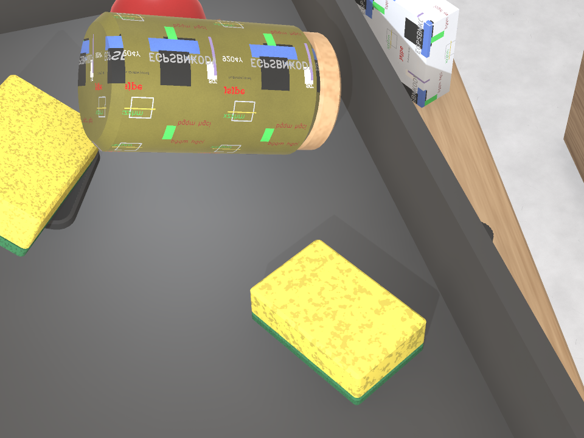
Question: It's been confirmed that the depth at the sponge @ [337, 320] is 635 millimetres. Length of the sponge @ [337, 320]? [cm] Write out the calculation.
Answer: Depth ≈ 63.5 cm (as stated)
Opposite edges: (278, 268), (398, 369)
Apparent size = √((398 - 278)² + (369 - 268)²) = 157 px
Focal length ≈ 1130 px
Actual size = depth × apparent size / focal length = 63.5 × 157 / 1130 = 8.8 cm
